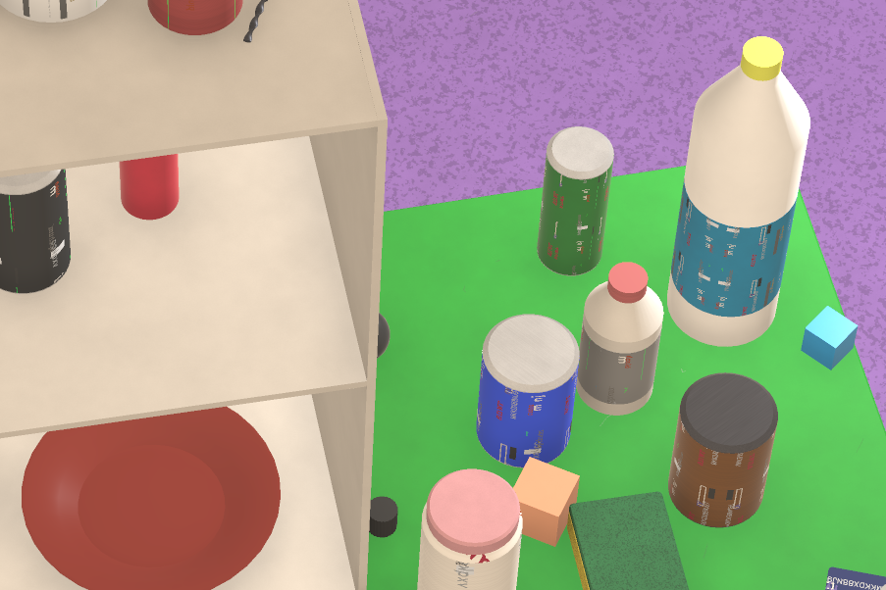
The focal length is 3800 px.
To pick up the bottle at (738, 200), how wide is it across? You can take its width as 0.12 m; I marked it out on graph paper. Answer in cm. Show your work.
Real span: about 12.0 cm (your figure)
There's nothing to calculate: the width is 12.0 cm.
